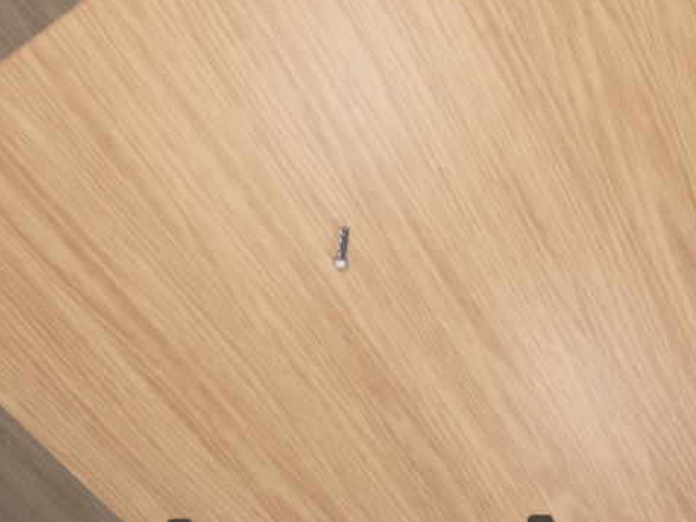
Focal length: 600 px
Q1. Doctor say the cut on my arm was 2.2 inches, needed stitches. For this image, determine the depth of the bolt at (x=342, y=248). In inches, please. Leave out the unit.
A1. 13.2

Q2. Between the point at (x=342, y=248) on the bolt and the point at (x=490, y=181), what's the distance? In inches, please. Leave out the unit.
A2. 3.5

